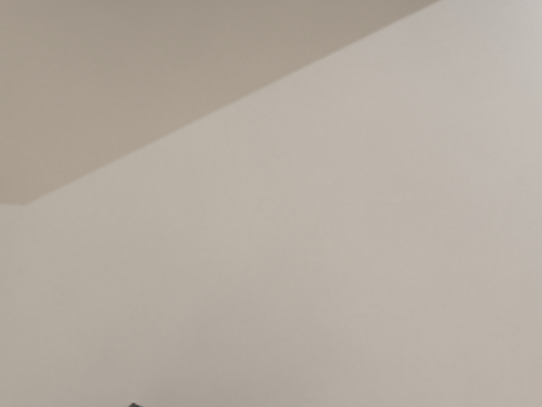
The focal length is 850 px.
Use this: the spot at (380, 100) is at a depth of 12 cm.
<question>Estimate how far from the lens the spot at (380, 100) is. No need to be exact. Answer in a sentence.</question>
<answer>It's 12 cm.</answer>
